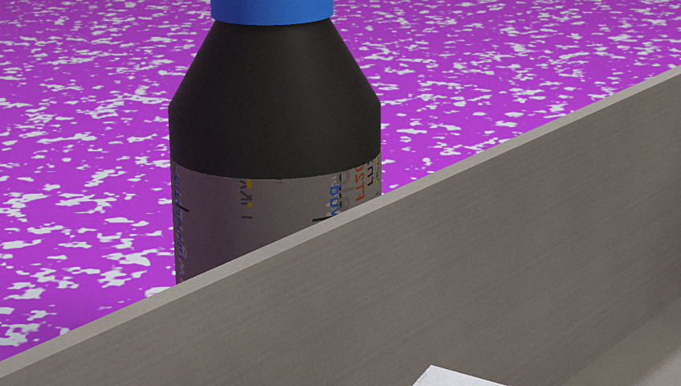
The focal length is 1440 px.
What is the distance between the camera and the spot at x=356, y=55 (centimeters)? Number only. 81.1
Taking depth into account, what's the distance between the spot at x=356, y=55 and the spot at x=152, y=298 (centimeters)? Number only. 57.2
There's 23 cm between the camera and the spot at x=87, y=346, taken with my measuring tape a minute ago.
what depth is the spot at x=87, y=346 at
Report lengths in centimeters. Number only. 23
